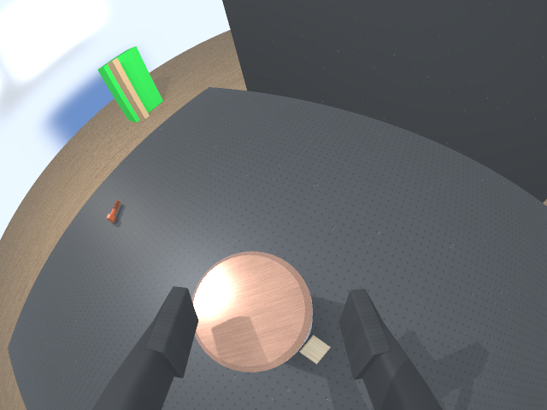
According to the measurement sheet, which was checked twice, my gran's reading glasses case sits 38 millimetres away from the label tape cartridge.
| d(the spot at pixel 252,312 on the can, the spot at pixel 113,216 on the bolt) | 332 millimetres |
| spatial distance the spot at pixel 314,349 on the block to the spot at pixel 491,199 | 334 millimetres |
